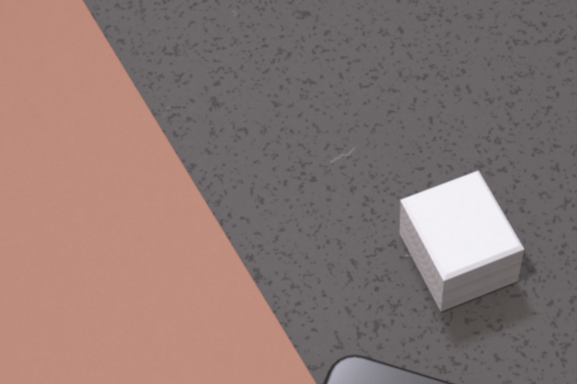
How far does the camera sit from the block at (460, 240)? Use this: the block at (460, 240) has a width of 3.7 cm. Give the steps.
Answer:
Physical span ≈ 3.7 cm (as stated)
Endpoints: (415, 262), (504, 217)
Span in pixels = √((504 - 415)² + (262 - 217)²) = 100 px
Focal length ≈ 1210 px
Distance from the camera = focal length · physical span / span in pixels = 1210 · 3.7 / 100 = 44.8 cm
